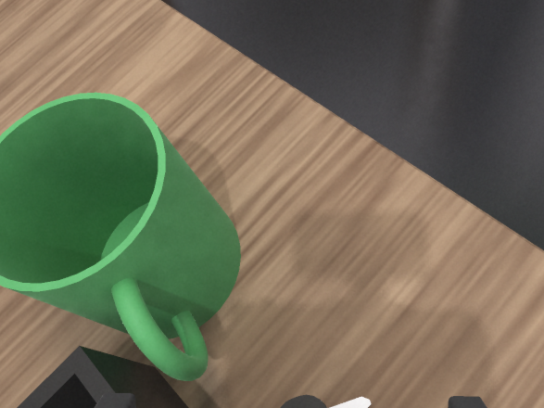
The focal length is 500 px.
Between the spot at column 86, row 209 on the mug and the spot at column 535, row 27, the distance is 125 cm.
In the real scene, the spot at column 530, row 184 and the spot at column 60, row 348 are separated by 100 cm, point to point.
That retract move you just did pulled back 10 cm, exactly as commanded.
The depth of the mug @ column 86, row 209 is 27 cm.
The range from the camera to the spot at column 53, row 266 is 25 cm.
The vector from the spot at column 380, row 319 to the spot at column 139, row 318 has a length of 12 cm.
